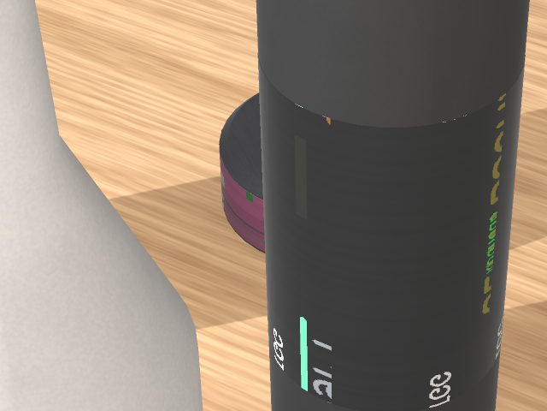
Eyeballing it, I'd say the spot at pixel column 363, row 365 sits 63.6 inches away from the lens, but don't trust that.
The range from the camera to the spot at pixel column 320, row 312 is 19.8 inches.
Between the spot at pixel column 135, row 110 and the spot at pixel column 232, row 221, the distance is 3.8 inches.
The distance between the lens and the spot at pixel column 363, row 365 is 20 inches.
